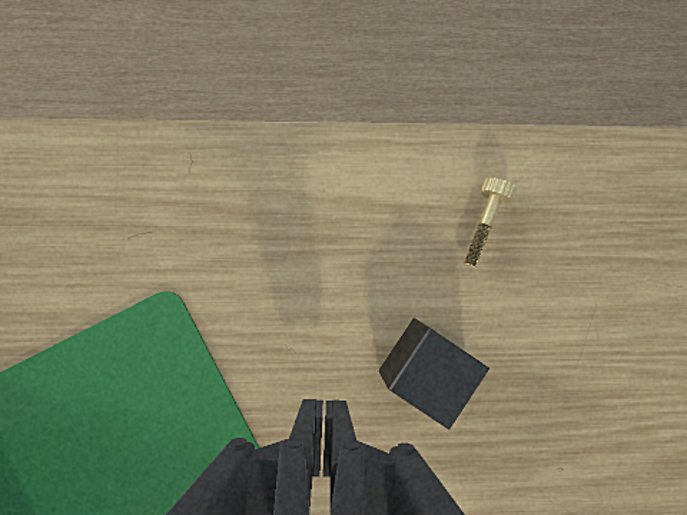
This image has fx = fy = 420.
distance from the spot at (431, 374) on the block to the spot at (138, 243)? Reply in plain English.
The segment joining the spot at (431, 374) on the block and the spot at (138, 243) has a length of 13.6 cm.
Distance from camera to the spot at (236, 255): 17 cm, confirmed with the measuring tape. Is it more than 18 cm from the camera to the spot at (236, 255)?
No.
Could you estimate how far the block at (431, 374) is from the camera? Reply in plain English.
The z-distance from the camera to the block at (431, 374) is 14.8 cm.
